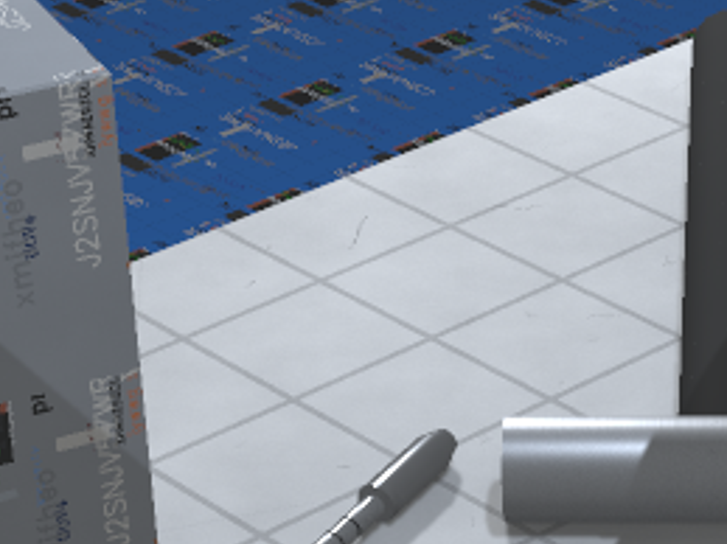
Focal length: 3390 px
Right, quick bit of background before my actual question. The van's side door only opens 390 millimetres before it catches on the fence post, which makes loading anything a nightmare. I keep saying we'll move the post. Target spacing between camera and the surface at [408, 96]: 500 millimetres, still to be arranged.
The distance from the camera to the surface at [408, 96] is 3200 millimetres.
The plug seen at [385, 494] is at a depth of 842 millimetres.
